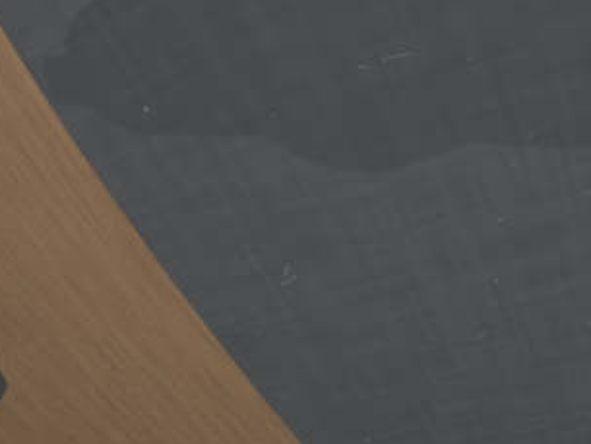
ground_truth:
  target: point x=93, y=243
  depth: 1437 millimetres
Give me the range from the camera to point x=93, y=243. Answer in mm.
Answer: 1437 millimetres
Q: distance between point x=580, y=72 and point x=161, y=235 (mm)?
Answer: 157 millimetres
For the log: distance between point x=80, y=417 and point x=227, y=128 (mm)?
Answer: 1974 millimetres
